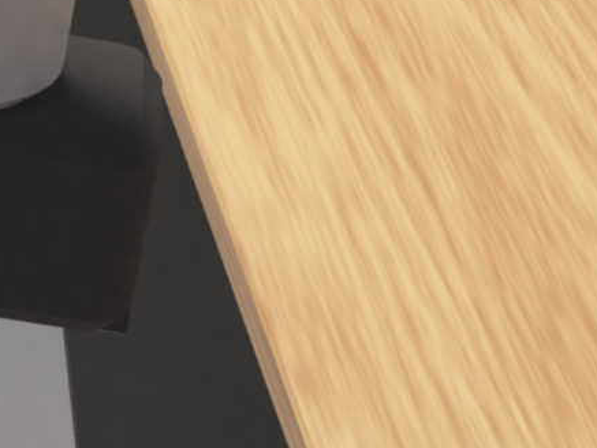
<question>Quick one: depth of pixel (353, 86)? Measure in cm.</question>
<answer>117.8 centimeters</answer>
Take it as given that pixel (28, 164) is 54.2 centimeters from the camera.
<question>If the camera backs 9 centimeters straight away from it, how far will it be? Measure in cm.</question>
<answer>63.2 centimeters</answer>
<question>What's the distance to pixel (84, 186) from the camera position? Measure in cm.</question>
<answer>54.4 centimeters</answer>
